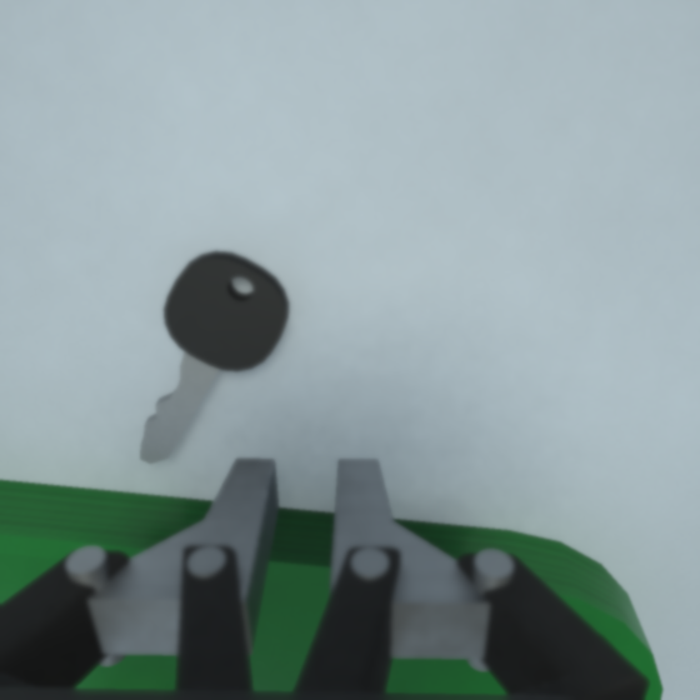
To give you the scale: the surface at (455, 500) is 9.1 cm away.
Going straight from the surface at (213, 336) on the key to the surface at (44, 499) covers 3.7 cm.
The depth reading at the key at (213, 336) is 7.8 cm.
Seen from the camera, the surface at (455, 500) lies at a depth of 9.1 cm.
